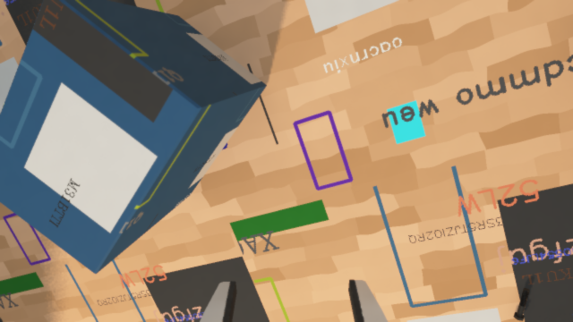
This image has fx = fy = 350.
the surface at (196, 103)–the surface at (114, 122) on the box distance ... 3.1 centimeters
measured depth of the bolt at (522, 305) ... 19.4 centimeters
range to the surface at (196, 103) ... 11 centimeters
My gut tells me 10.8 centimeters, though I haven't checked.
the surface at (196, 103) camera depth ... 11 centimeters
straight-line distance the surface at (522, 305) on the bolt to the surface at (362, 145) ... 12.8 centimeters
